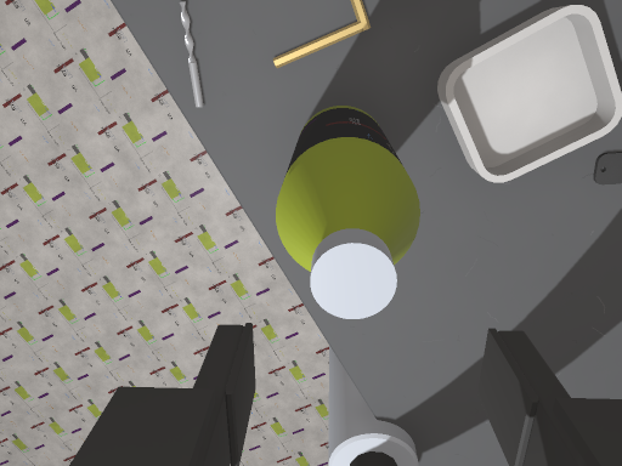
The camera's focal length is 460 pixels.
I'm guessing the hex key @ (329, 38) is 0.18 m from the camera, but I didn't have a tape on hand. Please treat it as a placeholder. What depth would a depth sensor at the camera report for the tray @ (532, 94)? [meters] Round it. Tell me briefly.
0.33 m.
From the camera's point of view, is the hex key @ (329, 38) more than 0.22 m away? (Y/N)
Y
